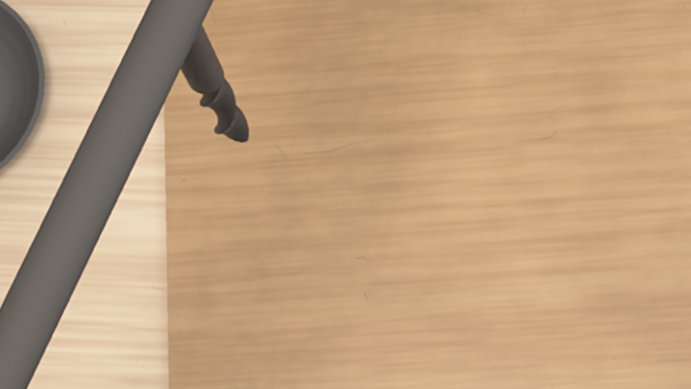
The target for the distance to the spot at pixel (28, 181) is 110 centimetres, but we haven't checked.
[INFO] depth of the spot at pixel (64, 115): 90 centimetres
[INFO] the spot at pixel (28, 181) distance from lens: 90 centimetres
